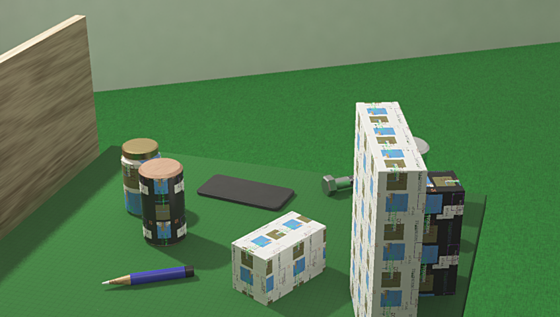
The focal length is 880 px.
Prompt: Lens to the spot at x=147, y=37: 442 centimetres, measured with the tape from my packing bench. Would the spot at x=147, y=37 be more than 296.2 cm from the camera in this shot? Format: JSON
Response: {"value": true}

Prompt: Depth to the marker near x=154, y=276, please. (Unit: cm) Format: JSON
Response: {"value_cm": 148.4}

